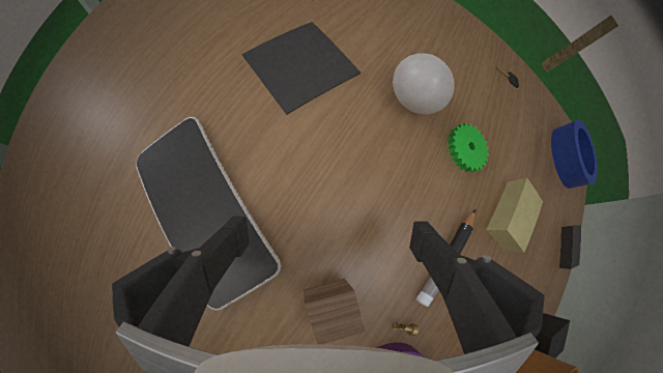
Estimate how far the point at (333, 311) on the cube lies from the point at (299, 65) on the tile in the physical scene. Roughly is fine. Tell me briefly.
Looks like 8 in.
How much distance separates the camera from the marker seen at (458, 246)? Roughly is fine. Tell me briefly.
Around 7 in.
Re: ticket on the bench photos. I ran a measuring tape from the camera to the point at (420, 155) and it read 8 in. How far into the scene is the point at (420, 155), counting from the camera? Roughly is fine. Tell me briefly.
I'll go with the given 8 in.
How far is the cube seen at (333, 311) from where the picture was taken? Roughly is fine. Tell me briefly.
It's 6 in away.
